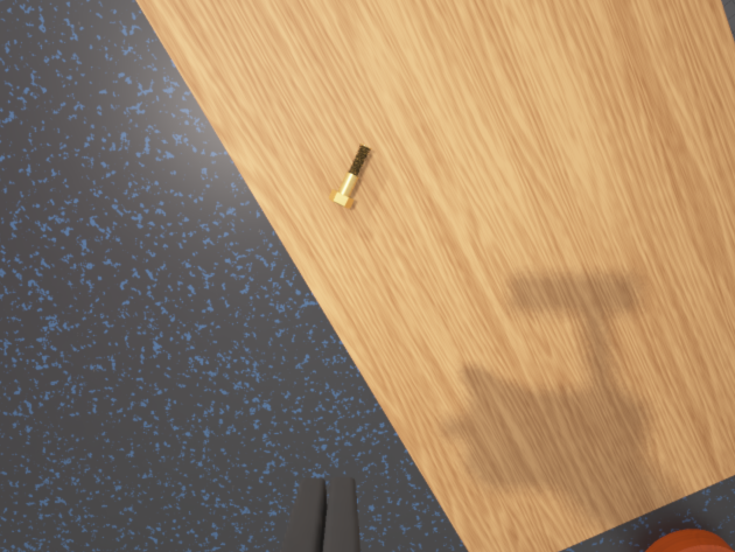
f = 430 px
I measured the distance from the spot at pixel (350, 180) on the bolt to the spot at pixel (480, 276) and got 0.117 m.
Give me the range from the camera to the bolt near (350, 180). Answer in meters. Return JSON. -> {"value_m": 0.287}
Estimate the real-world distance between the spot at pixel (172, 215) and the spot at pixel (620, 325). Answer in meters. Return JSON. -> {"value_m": 0.34}
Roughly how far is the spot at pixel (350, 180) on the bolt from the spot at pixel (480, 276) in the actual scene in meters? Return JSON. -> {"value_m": 0.117}
